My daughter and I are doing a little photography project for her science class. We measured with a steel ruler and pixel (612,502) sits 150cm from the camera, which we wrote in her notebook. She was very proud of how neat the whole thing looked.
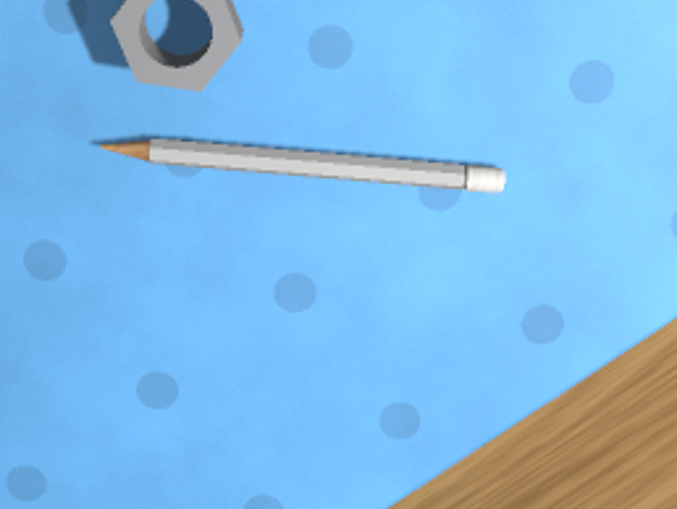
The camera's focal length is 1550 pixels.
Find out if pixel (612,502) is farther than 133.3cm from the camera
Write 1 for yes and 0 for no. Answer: 1
